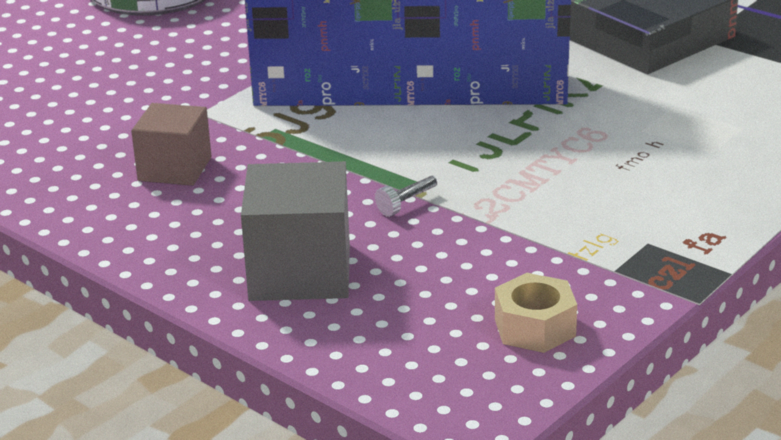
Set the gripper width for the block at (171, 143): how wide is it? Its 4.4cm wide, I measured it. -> 4.4cm.
